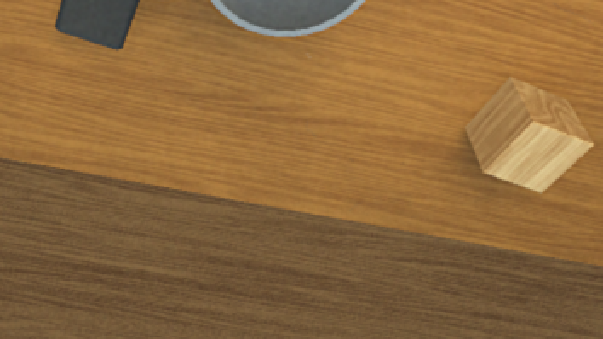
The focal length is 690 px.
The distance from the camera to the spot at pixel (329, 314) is 74.5 inches.
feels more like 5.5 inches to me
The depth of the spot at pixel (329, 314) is 74.5 inches.
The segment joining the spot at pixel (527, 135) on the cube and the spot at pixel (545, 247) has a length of 6.9 inches.
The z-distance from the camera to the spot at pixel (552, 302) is 75.6 inches.
